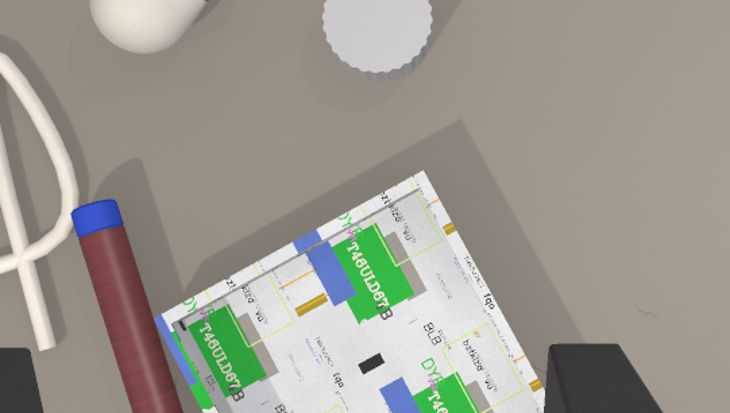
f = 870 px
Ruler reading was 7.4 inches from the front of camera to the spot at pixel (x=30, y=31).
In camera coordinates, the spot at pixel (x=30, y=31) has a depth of 7.4 inches.
